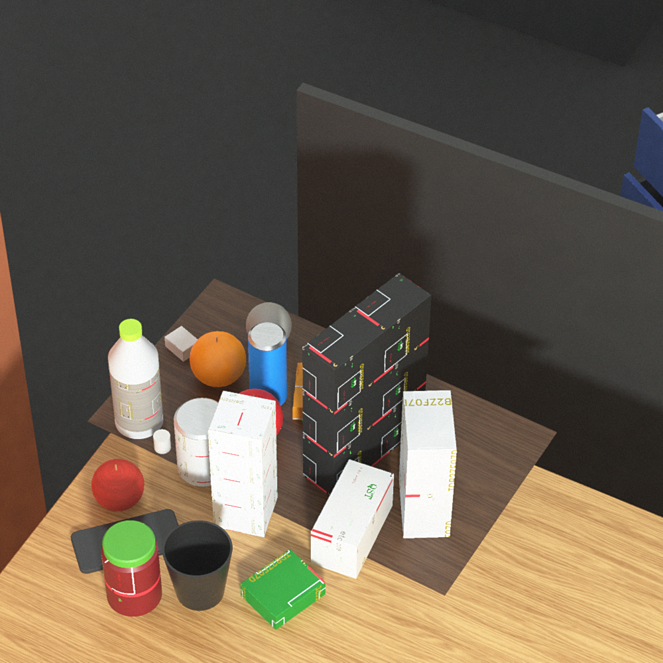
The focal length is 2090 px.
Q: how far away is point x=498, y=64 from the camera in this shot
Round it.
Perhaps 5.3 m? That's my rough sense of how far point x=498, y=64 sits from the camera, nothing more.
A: 4.6 m
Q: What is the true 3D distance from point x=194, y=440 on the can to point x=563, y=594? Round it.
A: 0.5 m
